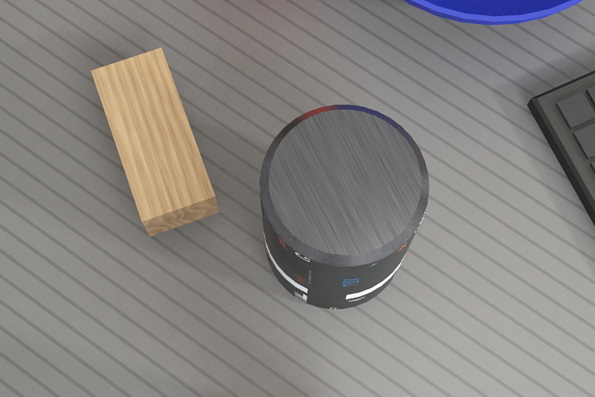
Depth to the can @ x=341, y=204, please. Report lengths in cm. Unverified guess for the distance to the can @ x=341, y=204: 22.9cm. The can @ x=341, y=204 sits about 42cm away.
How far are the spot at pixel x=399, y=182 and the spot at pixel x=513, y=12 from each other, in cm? About 17.1cm, straight-line.
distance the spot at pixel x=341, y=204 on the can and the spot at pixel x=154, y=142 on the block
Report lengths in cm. Straight line: 13.5cm.
